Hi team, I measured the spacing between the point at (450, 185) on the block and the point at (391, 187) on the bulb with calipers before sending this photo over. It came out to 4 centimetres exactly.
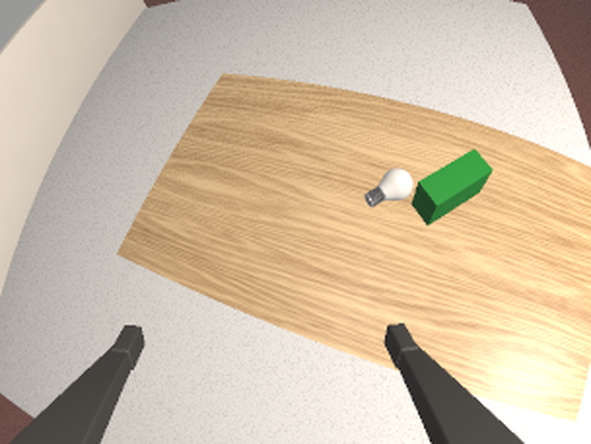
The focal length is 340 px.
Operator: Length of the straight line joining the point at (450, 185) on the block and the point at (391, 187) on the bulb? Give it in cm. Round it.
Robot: 4
